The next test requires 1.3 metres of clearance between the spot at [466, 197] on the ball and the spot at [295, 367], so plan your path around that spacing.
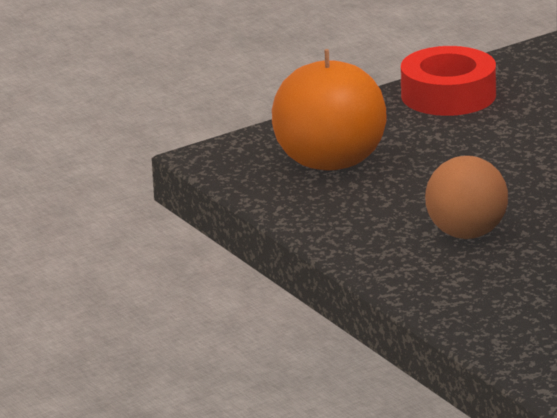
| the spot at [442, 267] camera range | 1.6 metres |
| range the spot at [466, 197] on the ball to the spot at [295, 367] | 1.7 metres |
